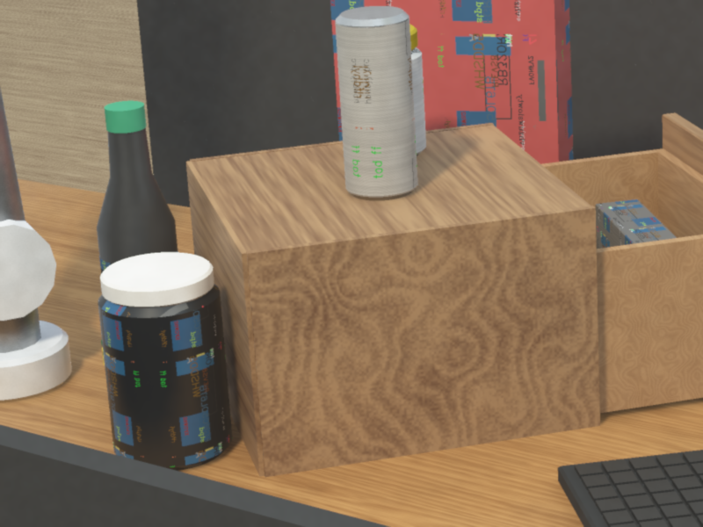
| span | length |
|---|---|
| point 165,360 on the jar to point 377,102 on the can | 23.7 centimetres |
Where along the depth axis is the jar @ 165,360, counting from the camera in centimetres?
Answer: About 143.9 centimetres
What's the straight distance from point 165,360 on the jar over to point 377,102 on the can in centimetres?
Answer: 23.7 centimetres
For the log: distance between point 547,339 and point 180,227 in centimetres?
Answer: About 62.7 centimetres
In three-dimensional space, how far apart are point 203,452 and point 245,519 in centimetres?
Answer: About 45.3 centimetres
